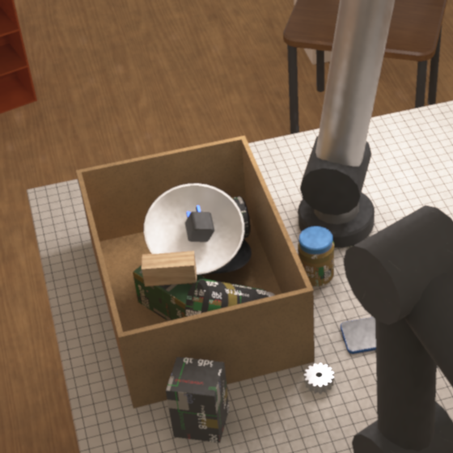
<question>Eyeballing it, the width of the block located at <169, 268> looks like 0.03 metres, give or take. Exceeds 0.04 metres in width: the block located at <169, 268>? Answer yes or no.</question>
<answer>Yes</answer>
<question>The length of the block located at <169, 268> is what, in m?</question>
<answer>~0.09 metres</answer>
